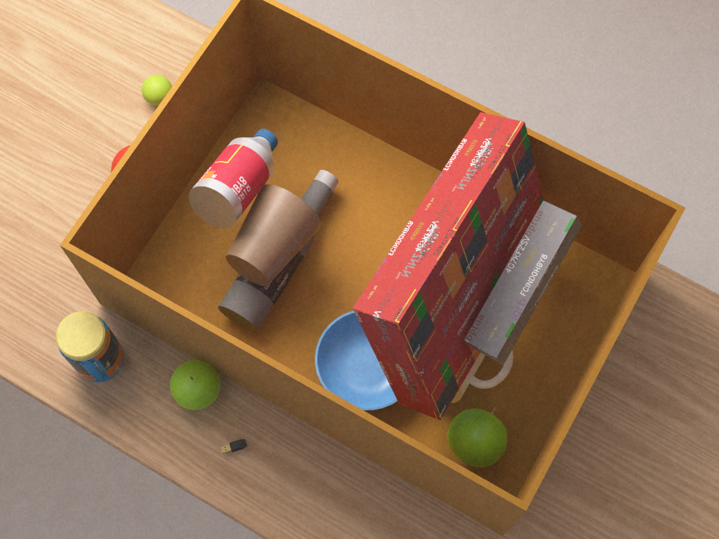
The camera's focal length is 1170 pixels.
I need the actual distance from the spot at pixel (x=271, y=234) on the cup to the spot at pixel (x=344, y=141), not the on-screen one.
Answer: Roughly 0.26 m.
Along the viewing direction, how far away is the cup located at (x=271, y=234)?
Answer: 1.42 m or so.
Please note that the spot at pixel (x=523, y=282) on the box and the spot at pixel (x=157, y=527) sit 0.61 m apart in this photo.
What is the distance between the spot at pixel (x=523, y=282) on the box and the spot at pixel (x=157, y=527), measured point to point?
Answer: 0.61 m
